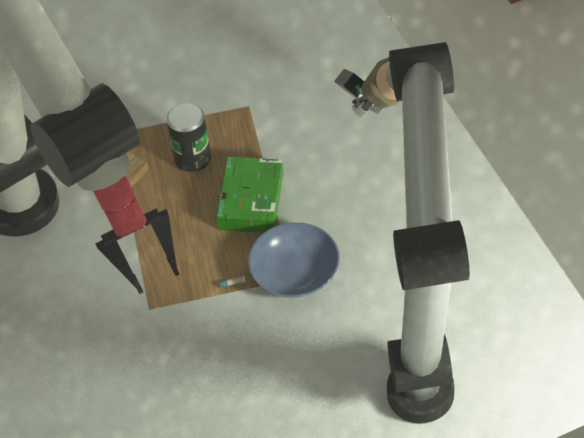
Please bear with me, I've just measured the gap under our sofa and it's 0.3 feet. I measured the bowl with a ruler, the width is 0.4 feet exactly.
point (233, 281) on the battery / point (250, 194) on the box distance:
0.4 feet
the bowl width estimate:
0.4 feet
